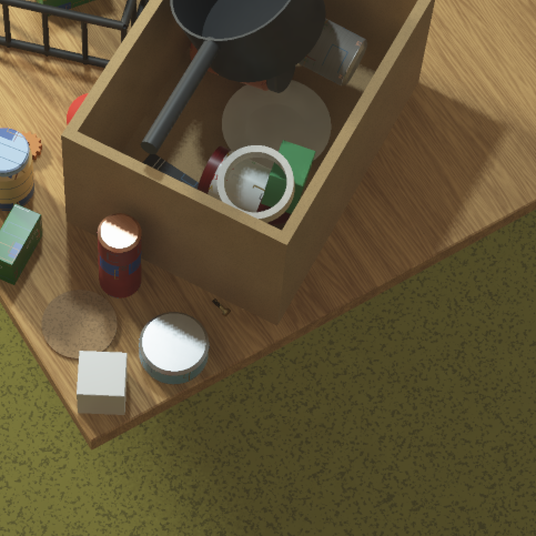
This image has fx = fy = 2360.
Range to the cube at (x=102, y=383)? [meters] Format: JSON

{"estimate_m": 2.81}

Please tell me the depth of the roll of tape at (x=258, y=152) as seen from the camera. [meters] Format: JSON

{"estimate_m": 2.85}

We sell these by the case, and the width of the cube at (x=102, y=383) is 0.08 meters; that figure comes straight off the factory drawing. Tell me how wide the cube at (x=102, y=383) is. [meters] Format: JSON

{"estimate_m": 0.08}

